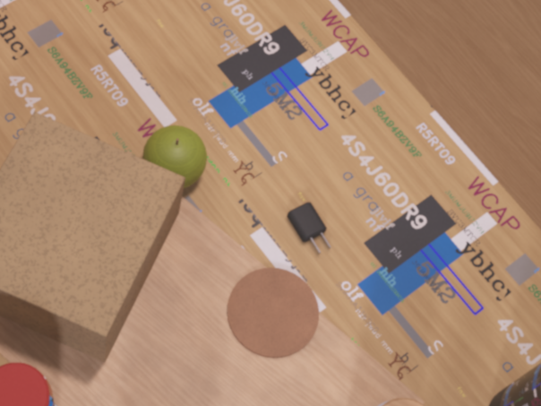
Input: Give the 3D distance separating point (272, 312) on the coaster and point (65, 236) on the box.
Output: approximately 225 mm
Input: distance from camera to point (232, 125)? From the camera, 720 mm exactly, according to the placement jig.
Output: 720 mm
